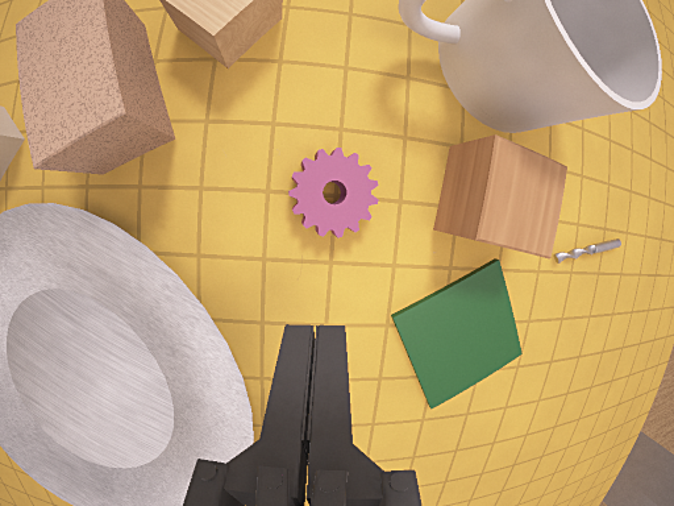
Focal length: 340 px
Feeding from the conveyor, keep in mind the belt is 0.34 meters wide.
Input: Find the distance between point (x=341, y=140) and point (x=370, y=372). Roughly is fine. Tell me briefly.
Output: Around 0.12 meters, point to point.
